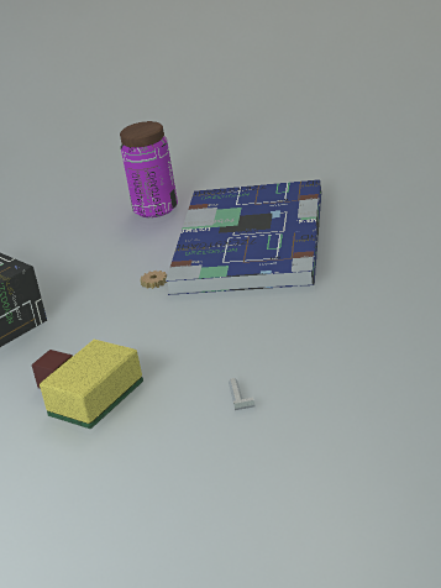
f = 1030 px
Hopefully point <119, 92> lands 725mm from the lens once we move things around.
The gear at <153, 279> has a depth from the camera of 1227mm.
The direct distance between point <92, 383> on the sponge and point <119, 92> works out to 1015mm.
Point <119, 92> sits 1895mm from the camera.
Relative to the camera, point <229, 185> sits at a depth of 1453mm.
